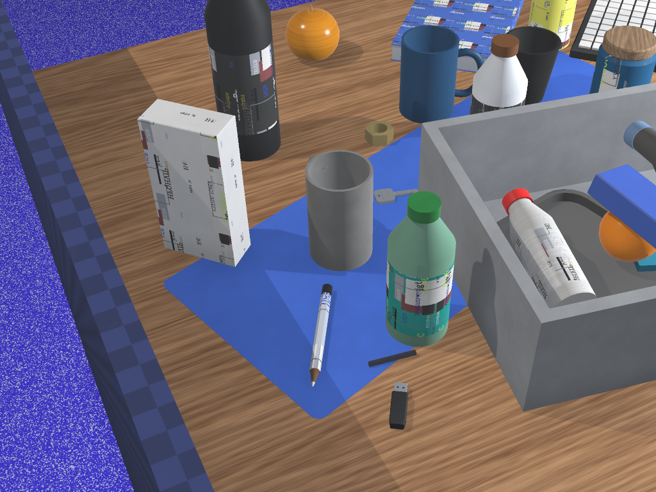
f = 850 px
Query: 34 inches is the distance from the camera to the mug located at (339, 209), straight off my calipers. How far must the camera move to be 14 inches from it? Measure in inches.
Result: 20
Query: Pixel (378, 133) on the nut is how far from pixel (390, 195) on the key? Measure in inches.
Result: 4.3
